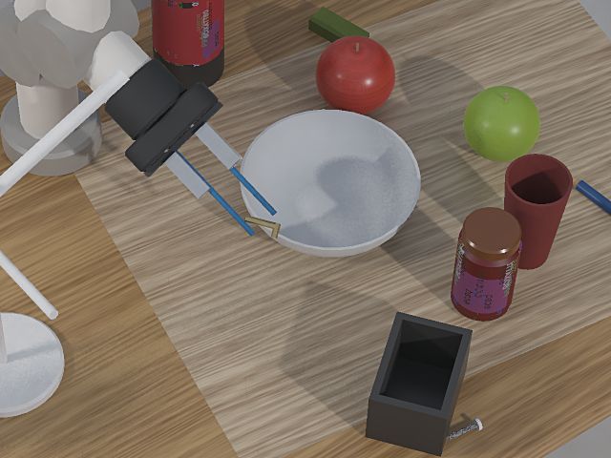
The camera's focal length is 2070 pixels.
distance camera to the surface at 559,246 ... 2.09 m
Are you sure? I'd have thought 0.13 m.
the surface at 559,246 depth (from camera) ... 2.09 m
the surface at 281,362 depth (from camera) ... 1.99 m
